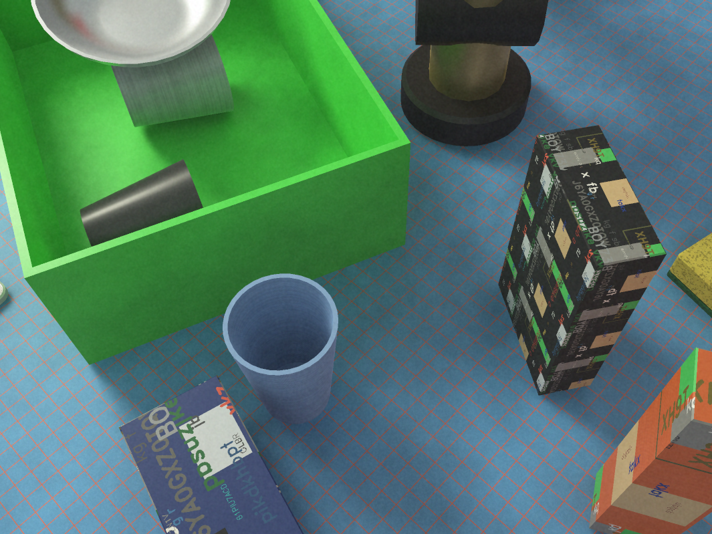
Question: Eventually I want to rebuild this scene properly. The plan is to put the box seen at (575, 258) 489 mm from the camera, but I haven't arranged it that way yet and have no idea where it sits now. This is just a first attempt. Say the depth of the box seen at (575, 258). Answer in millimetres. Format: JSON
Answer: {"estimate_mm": 409}

